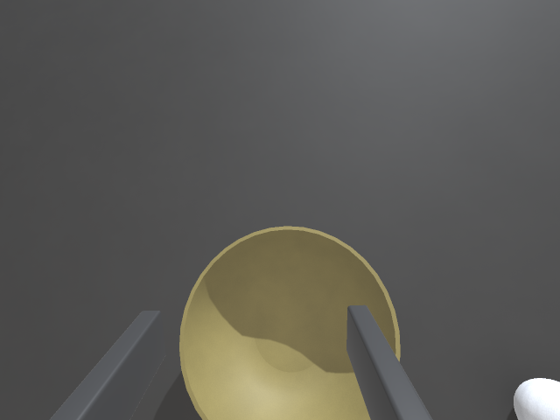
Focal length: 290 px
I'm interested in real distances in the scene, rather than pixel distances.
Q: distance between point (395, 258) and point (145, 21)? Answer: Roughly 49.4 cm in a straight line.
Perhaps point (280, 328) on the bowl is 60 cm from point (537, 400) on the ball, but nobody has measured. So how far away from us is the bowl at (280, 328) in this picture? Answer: Maybe 25.5 cm.
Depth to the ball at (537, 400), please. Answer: 19.3 cm.
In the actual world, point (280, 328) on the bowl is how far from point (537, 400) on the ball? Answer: Roughly 18.2 cm.
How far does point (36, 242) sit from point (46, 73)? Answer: 27 cm or so.
